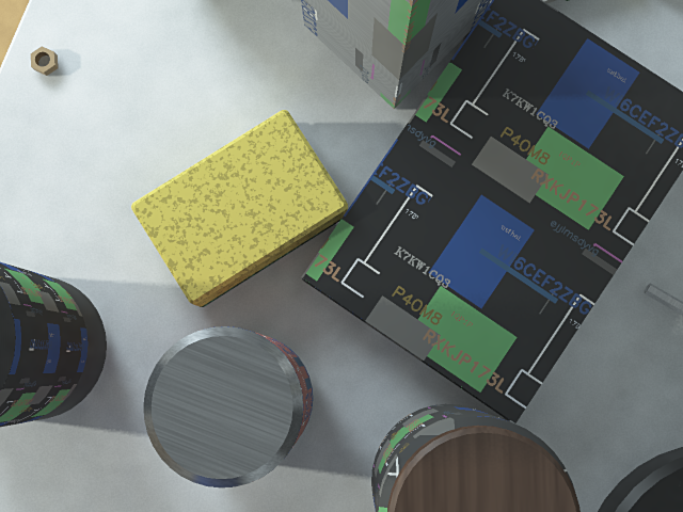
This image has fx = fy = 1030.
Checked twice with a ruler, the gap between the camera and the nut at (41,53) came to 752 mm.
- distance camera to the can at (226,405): 567 mm
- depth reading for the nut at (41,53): 752 mm
